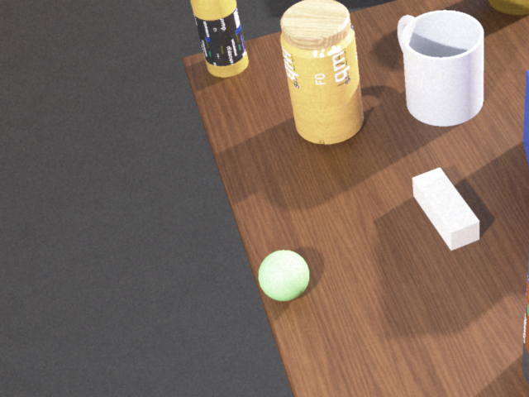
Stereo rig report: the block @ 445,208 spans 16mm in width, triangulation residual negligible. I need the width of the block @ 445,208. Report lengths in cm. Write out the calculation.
Actual span = 1.6 cm (as stated)
No estimate is needed, so the answer is 1.6 cm.
